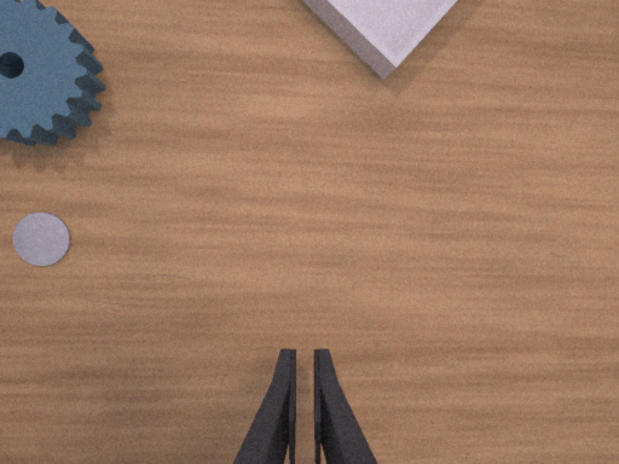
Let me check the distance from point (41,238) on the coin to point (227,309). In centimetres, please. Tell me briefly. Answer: My estimate is 7.6 cm.
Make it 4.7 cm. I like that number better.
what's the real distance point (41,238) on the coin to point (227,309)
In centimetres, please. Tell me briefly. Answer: 7.6 cm
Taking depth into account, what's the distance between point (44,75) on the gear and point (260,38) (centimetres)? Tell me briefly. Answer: That's roughly 8 cm.
